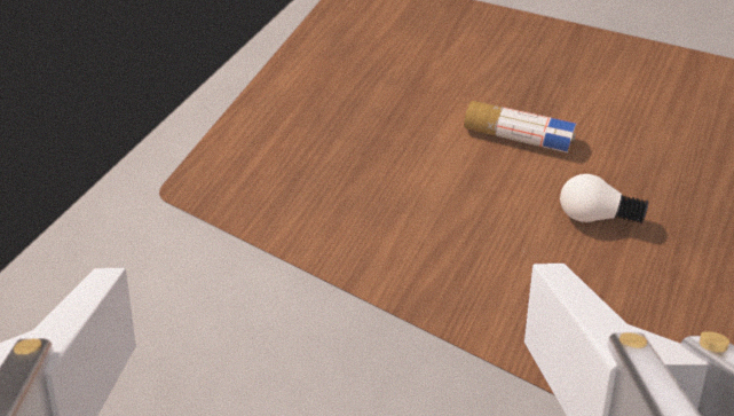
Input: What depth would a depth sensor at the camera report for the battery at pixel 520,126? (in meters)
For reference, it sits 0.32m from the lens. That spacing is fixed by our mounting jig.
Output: 0.32m
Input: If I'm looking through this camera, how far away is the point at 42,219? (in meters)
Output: 0.557m
